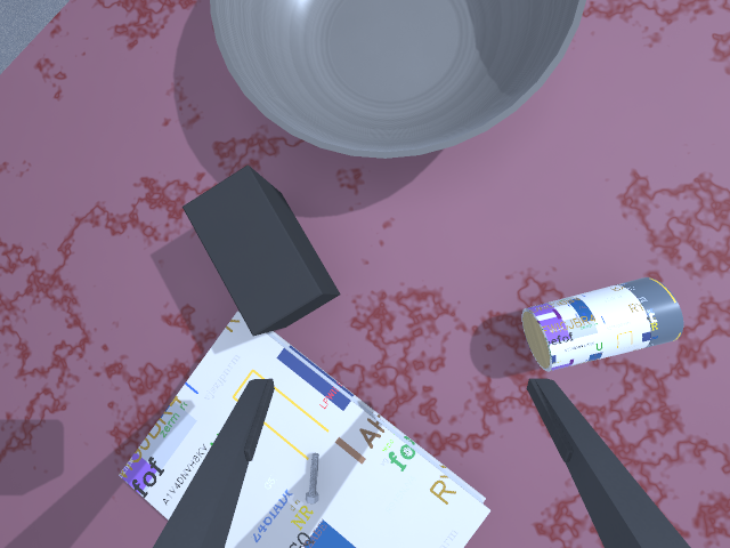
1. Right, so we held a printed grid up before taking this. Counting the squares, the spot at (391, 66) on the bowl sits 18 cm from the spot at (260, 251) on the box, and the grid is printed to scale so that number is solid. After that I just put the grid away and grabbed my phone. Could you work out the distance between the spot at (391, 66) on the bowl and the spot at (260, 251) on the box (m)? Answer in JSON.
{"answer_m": 0.18}
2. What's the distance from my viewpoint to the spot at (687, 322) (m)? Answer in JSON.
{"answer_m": 0.257}
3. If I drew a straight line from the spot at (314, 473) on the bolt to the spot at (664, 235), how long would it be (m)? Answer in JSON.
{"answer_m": 0.299}
